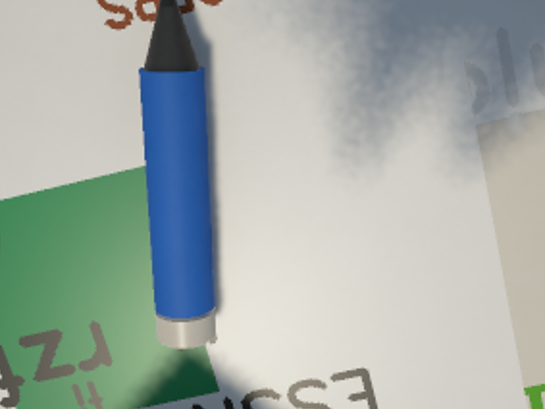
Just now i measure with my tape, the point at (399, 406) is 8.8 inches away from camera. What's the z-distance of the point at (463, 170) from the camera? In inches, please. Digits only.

8

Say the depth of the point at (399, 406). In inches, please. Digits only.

8.8

